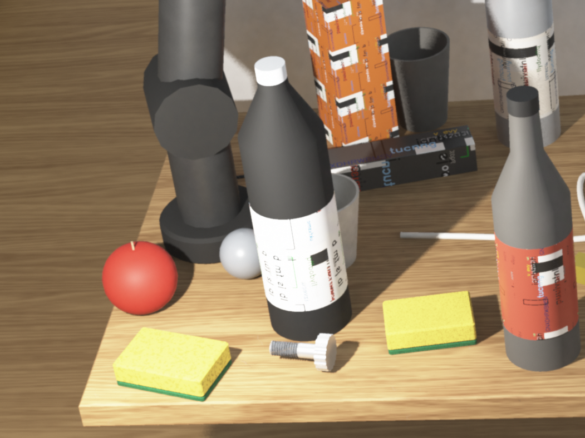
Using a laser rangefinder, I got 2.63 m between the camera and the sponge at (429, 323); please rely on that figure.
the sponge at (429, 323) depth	2.63 m.
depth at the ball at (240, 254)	2.8 m.
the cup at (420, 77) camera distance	3.06 m.
